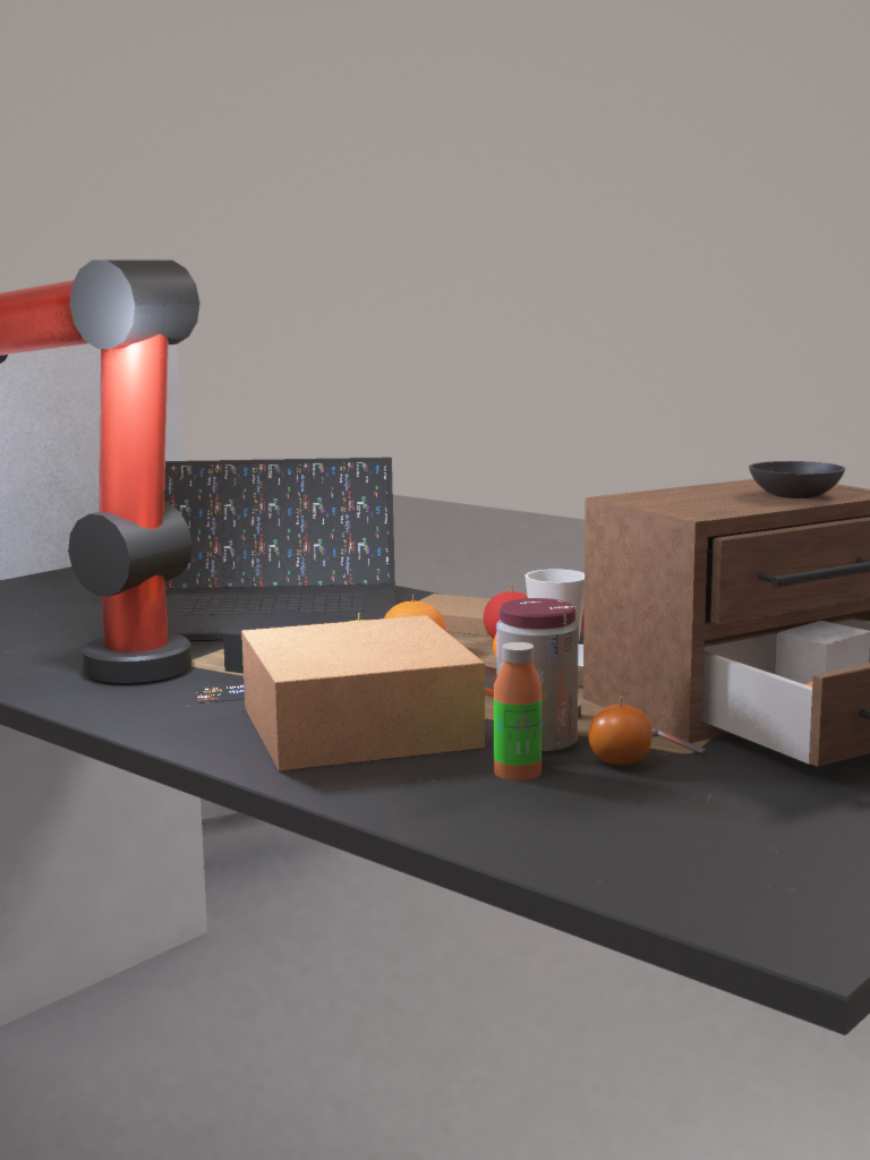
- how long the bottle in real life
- 0.13 m
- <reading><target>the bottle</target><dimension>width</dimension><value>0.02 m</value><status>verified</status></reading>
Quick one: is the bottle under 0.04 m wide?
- yep
